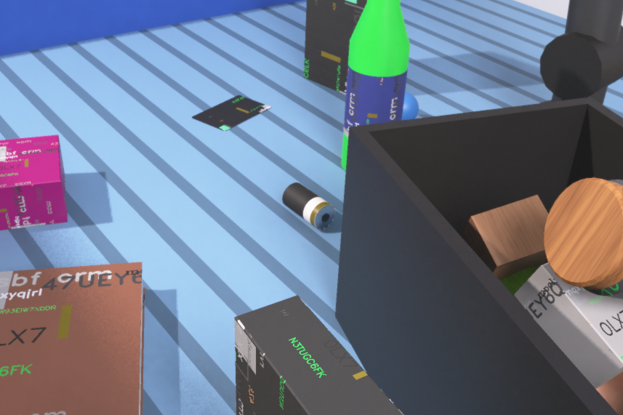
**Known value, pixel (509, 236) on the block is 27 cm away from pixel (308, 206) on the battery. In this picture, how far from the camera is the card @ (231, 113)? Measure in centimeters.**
92

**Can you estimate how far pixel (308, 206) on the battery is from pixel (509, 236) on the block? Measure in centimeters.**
27

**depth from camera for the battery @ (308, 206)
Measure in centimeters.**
71

